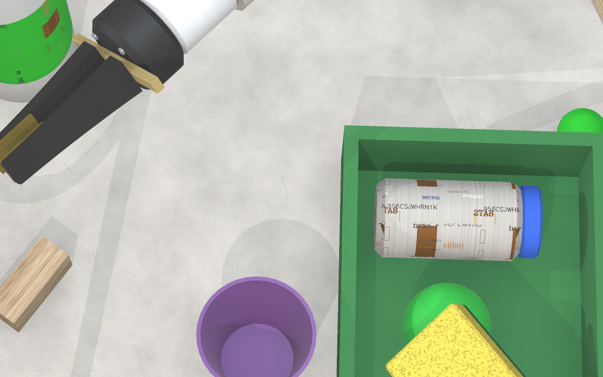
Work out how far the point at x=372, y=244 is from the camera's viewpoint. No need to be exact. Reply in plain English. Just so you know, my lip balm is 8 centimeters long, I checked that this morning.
It's roughly 148 centimeters from the lens.
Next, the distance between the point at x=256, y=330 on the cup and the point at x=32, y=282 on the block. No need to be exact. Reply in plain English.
Around 18 centimeters.
